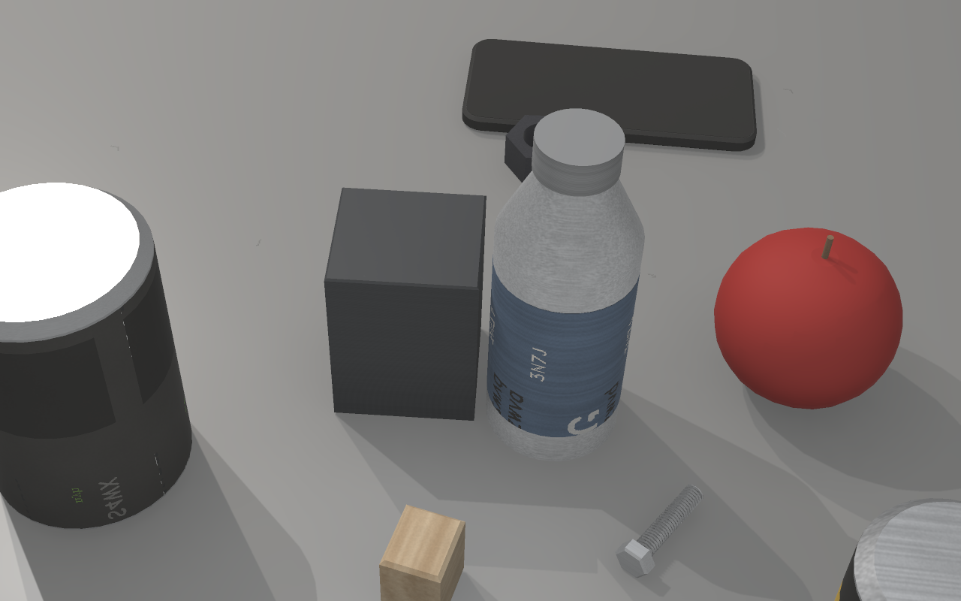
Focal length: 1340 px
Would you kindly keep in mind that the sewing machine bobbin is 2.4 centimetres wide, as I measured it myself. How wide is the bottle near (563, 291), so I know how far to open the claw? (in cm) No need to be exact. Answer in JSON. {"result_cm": 5}
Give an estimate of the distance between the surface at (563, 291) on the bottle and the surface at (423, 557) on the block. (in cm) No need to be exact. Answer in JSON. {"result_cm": 10}
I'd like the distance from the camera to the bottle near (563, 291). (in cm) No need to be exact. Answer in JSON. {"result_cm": 45}
